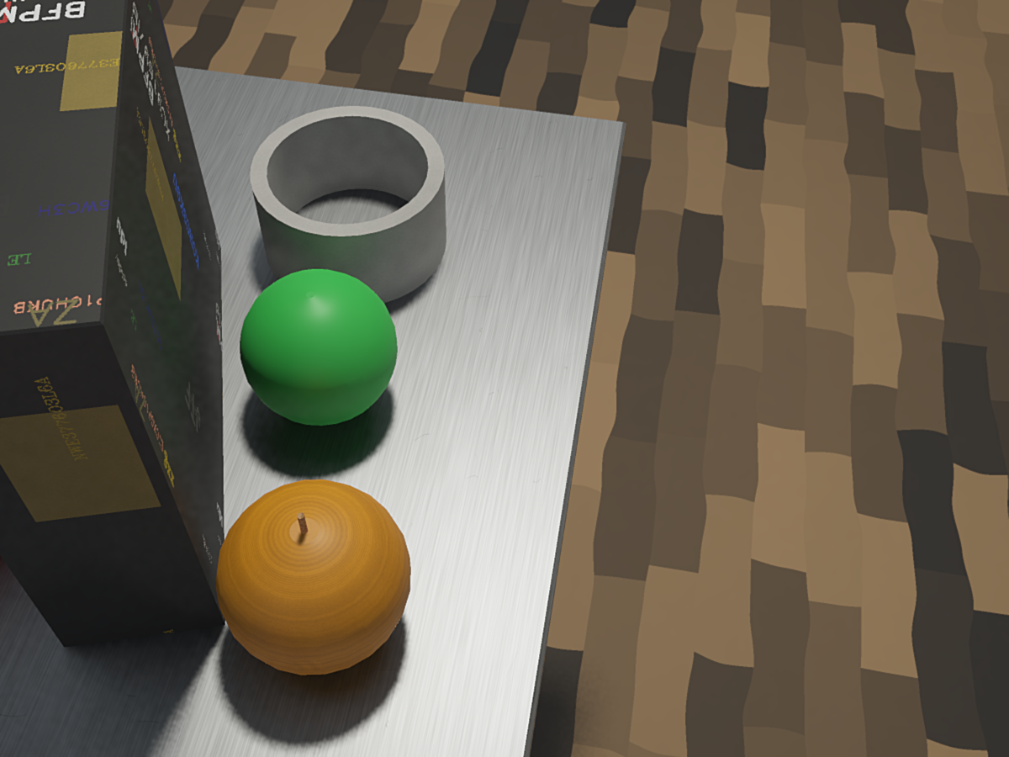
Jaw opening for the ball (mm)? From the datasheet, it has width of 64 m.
I think there's been a mix-up: it looks like 64 mm, not 64 m.
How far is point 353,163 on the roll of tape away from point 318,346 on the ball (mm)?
162 mm.
